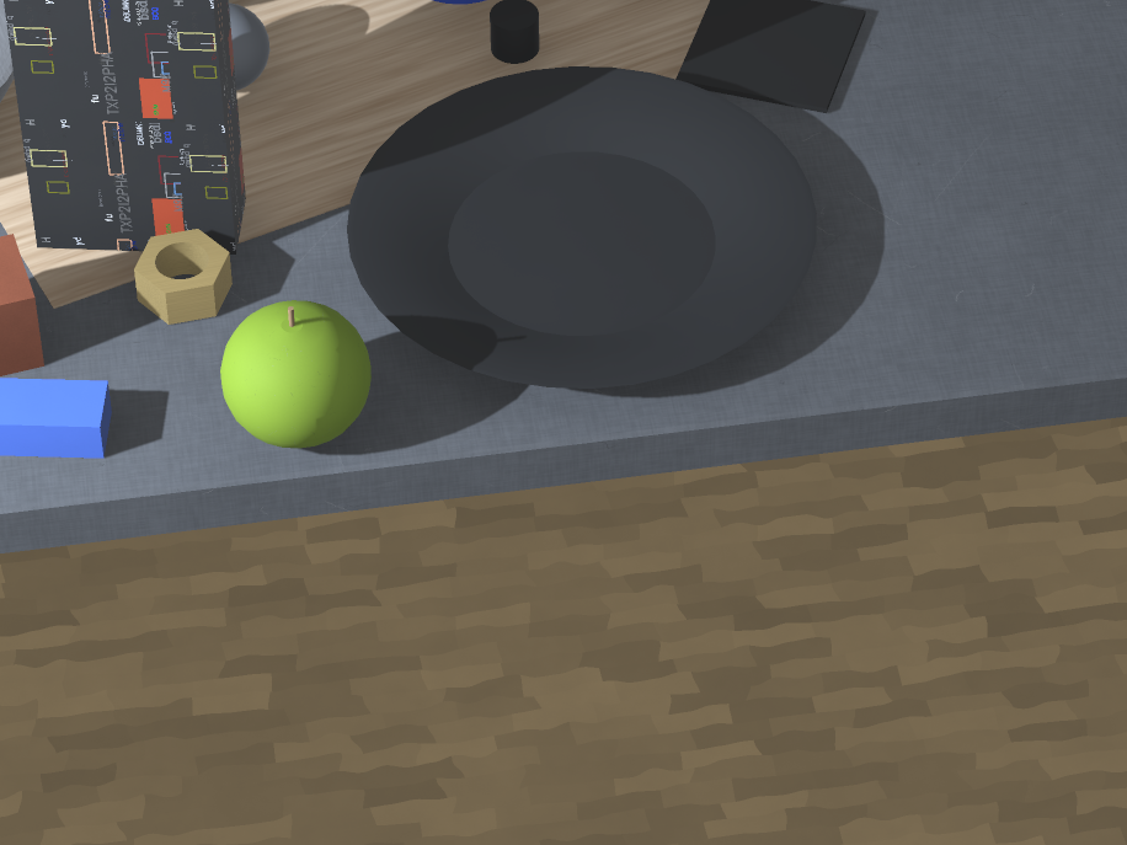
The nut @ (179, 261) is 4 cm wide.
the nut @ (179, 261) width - 4 cm
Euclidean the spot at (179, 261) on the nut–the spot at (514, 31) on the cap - 19 cm
